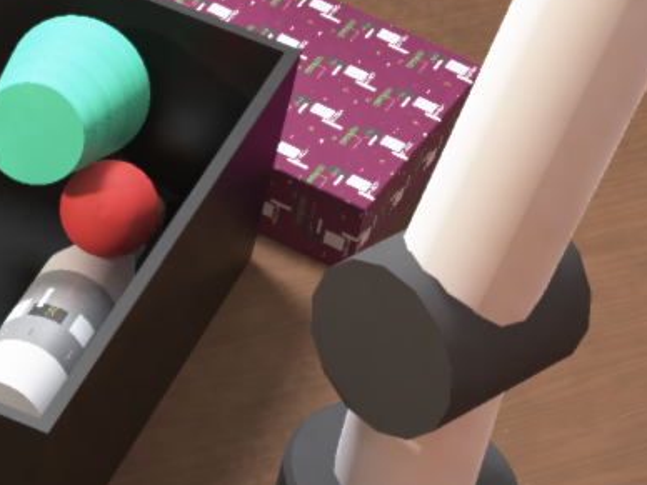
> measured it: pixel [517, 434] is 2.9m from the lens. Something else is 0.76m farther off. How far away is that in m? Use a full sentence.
It works out to 3.66m.
